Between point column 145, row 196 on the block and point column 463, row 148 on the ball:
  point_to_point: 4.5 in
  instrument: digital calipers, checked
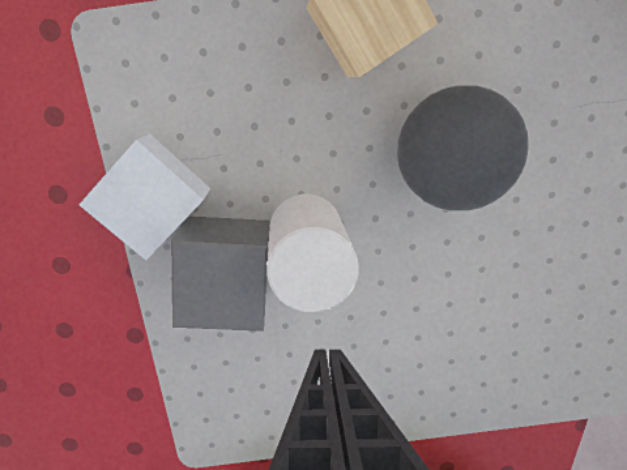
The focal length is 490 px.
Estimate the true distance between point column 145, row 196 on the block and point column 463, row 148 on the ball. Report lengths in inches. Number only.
4.5
